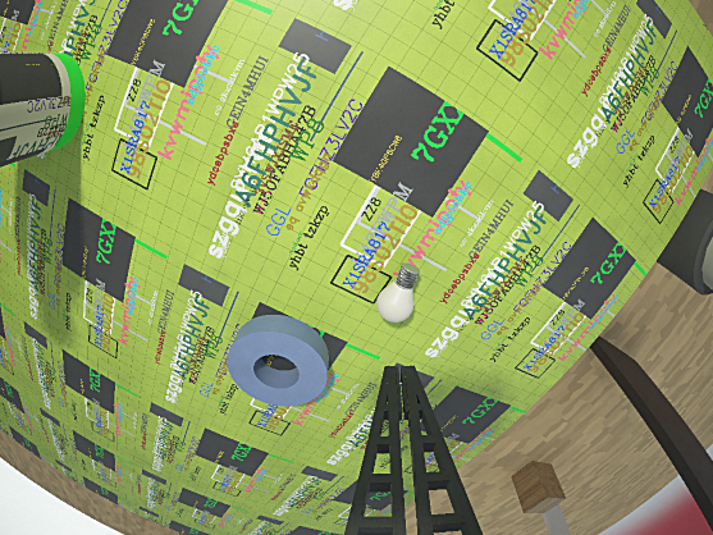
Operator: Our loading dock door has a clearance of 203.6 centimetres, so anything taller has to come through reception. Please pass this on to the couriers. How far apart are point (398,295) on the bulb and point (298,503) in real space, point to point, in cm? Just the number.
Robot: 32.2
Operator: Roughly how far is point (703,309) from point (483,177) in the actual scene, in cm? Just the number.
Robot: 201.6
